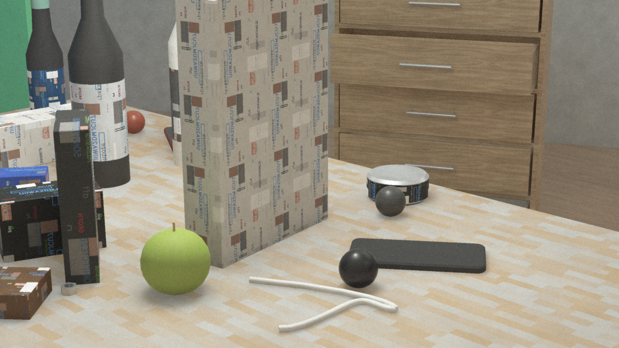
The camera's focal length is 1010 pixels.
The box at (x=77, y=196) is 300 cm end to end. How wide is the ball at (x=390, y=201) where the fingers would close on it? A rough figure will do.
roughly 4 cm
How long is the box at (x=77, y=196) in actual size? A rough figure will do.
300 cm can't be right. It looks like about 19 cm.
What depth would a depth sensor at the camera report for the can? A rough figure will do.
Close to 134 cm.
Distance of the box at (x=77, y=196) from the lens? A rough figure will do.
Maybe 107 cm.
